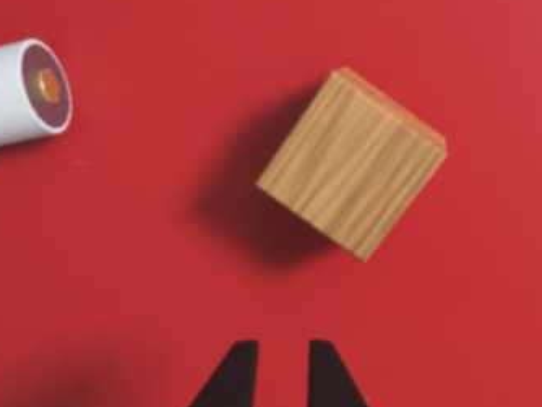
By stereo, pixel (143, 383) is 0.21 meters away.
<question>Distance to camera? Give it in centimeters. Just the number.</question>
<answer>21</answer>
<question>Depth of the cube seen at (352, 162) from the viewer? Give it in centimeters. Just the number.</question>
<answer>15.5</answer>
